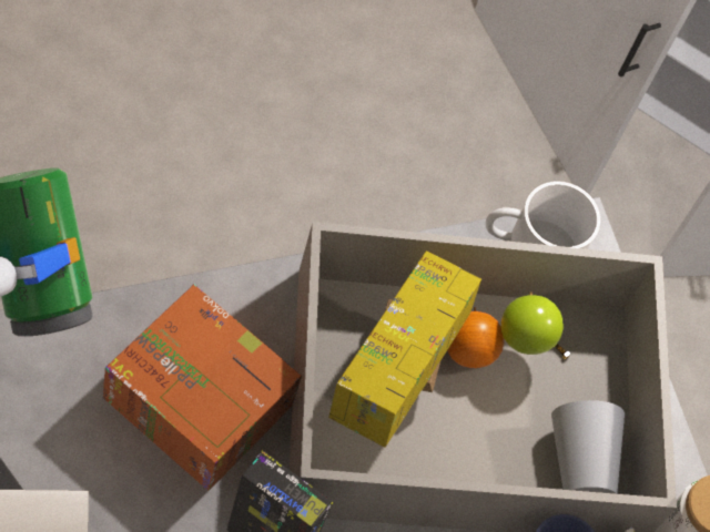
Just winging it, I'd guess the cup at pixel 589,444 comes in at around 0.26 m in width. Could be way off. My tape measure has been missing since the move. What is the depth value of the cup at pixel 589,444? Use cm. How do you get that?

Real size ≈ 7.0 cm
Endpoints: (556, 443), (620, 448)
Apparent size = √((620 − 556)² + (448 − 443)²) = 64 px
Focal length ≈ 1780 px
Depth = focal length × real size ÷ apparent size = 1780 × 7.0 ÷ 64 = 194.7 cm
